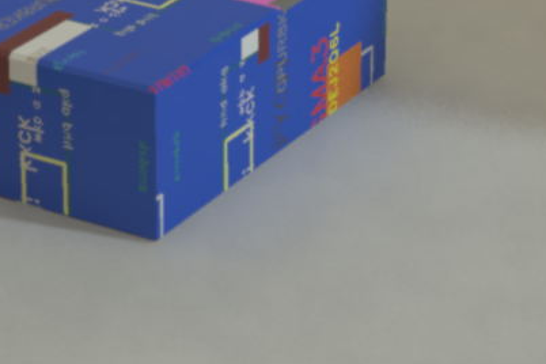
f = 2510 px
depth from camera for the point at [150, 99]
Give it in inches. 15.4 in
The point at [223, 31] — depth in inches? 16.2 in
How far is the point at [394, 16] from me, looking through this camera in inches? 19.3 in
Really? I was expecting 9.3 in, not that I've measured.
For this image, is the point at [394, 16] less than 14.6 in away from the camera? no
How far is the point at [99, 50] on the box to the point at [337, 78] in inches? 2.2 in
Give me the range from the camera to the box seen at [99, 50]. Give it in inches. 15.9 in
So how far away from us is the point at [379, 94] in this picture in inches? 18 in
